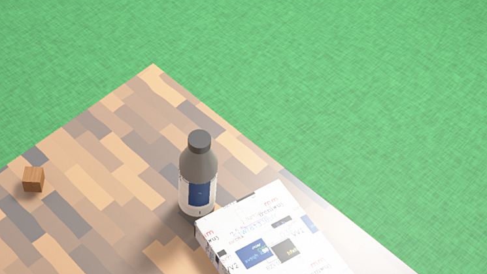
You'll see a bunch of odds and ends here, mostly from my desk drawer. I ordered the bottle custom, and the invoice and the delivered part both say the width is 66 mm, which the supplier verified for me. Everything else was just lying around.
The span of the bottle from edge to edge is 66 mm.
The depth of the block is 1507 mm.
